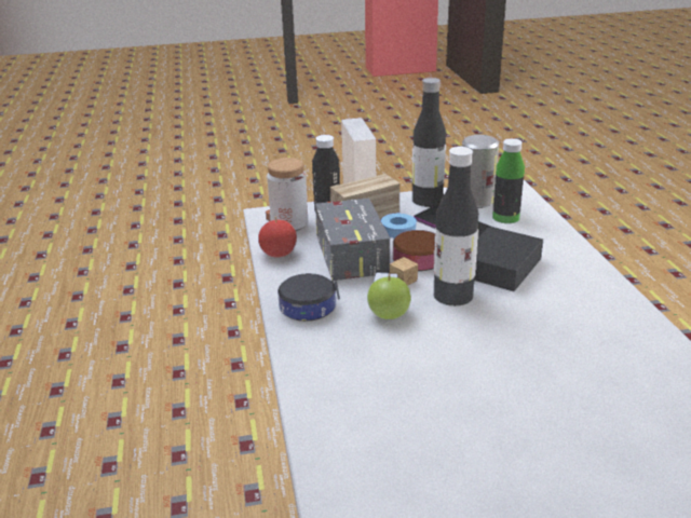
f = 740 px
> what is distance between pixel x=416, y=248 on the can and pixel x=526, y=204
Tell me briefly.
About 12.6 inches apart.
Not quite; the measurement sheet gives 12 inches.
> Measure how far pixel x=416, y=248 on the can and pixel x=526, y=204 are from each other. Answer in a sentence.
It comes to 12 inches.
